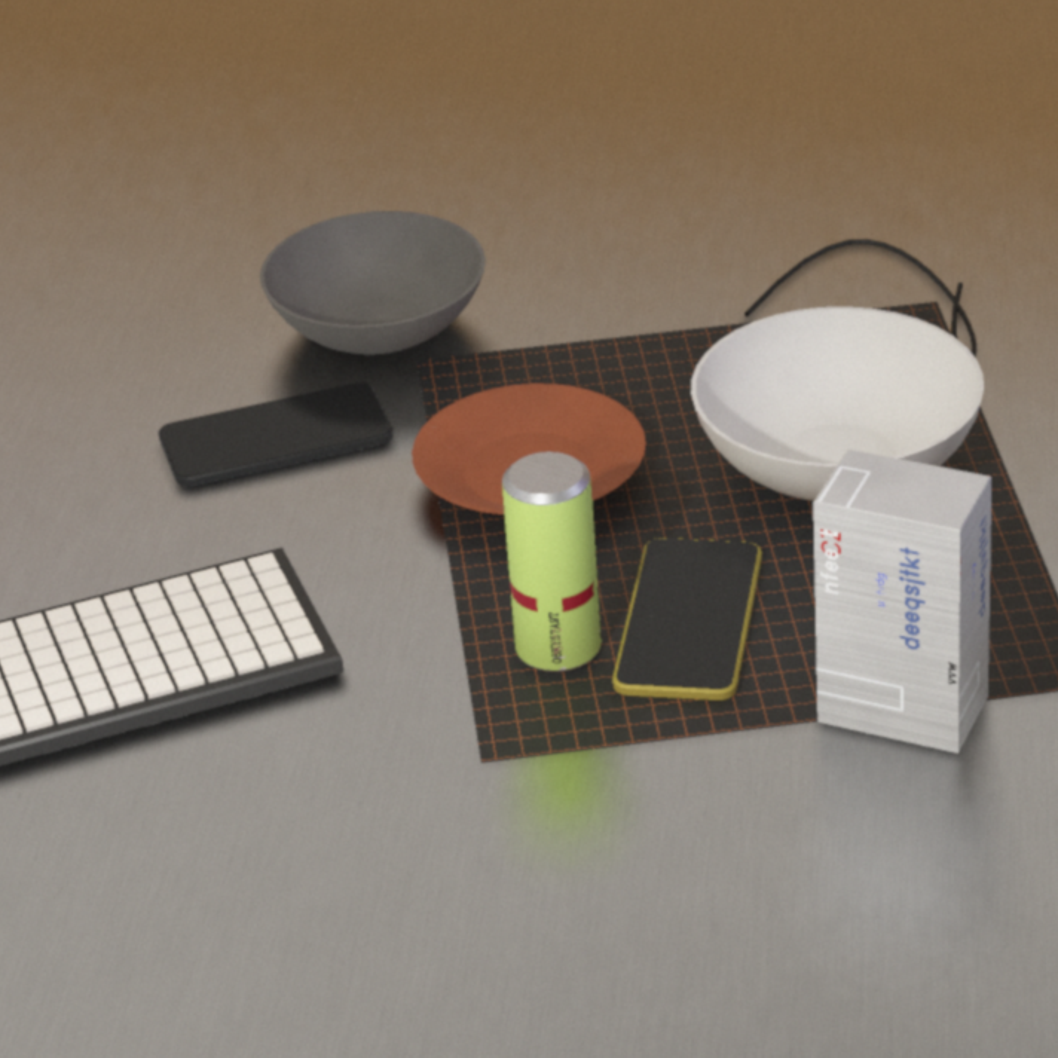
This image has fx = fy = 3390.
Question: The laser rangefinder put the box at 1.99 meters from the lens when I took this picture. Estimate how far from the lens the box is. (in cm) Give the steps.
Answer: Depth = 199.0 cm (as stated)
Answer: 199.0 cm
